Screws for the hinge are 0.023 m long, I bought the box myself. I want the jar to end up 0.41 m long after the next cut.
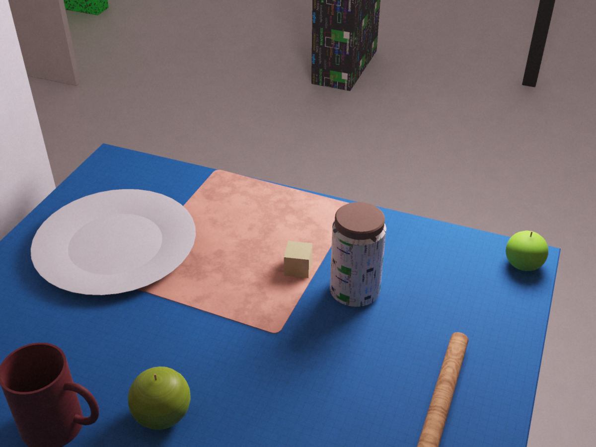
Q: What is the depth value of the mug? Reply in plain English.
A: Approximately 0.884 m.
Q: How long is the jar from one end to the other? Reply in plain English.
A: I'd say 0.156 m.
